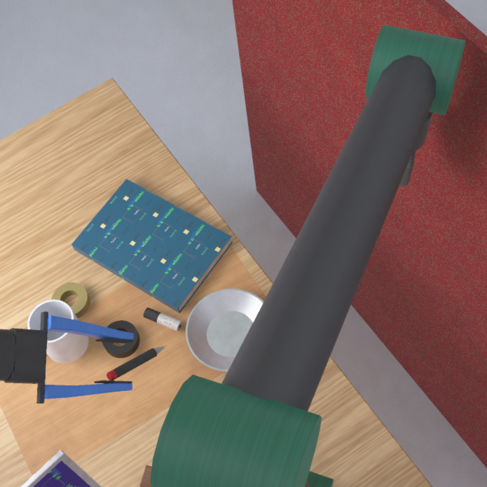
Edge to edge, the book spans 16.4 cm.
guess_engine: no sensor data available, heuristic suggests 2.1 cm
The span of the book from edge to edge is 16.4 cm.
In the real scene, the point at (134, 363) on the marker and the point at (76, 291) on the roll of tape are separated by 35.5 cm, point to point.
